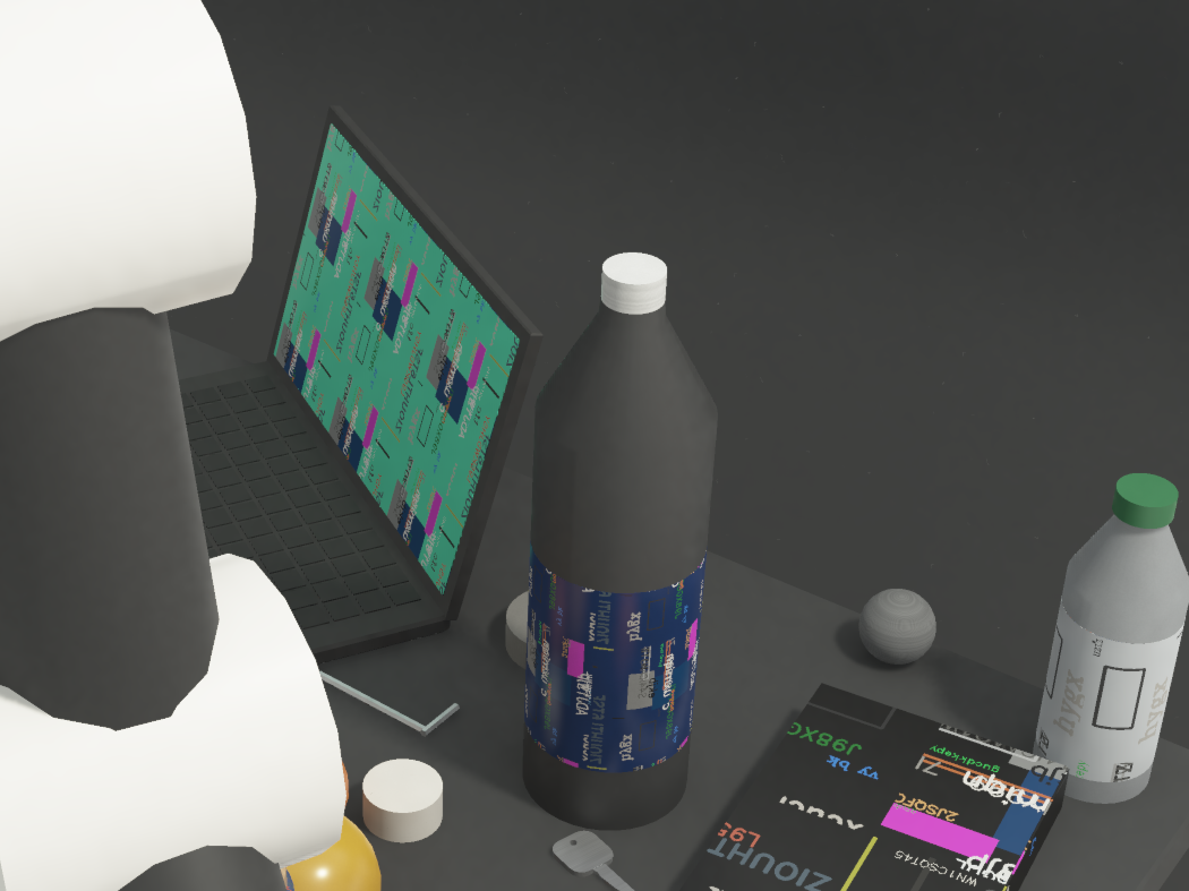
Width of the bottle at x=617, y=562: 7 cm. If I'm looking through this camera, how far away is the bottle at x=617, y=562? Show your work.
Physical size = 7.0 cm (as stated)
Endpoints: (530, 538), (705, 544)
Size in pixels = sqrt((705 - 530)^2 + (544 - 538)^2) = 175 px
Focal length: about 2450 px
Distance from the camera = focal length * physical size / size in pixels = 2450 * 7.0 / 175 = 98.0 cm
